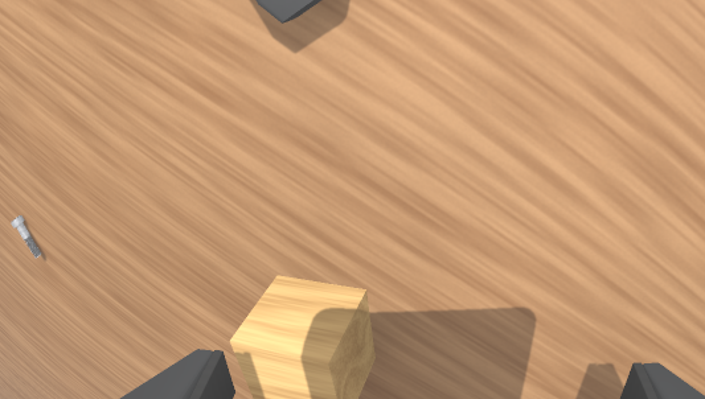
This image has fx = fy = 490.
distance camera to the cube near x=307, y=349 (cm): 11
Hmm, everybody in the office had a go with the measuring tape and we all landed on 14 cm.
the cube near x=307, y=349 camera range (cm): 14
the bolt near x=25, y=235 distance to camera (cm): 23
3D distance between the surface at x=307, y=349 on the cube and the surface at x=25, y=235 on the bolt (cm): 19
